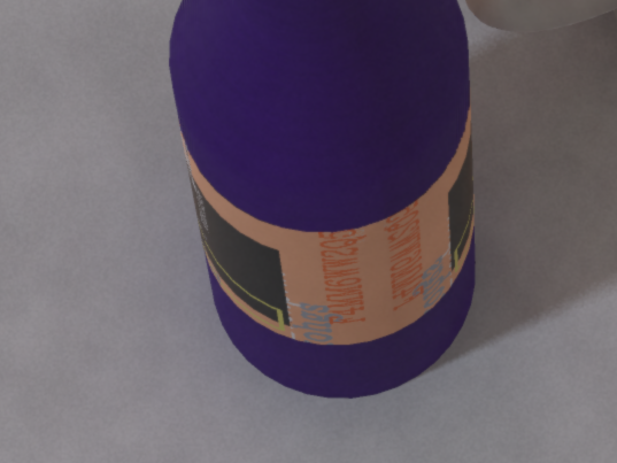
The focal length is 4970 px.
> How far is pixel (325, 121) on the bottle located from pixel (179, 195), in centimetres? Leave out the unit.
16.9
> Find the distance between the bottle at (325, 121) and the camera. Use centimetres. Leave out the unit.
96.8
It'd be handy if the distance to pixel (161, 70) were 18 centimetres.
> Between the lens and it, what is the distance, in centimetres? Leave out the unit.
114.3
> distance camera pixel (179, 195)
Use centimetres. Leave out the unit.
113.3
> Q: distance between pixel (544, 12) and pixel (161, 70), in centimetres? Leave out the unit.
9.2
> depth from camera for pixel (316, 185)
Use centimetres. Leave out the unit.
98.3
